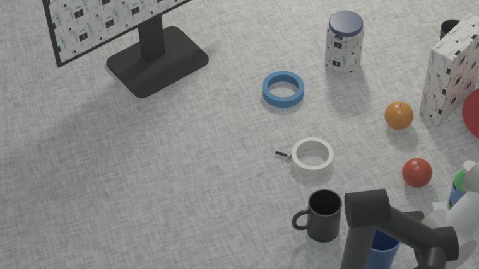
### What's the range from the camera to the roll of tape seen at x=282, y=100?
about 2.33m

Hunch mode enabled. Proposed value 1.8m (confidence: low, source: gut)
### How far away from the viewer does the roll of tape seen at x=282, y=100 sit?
about 2.33m

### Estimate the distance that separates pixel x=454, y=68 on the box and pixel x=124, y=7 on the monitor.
about 0.76m

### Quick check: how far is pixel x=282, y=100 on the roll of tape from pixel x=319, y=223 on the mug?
about 0.4m

